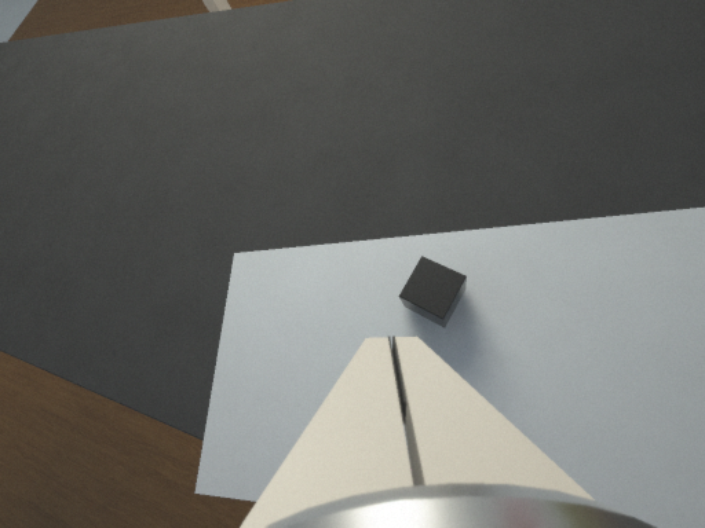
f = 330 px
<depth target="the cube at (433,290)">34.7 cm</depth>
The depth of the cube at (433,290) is 34.7 cm.
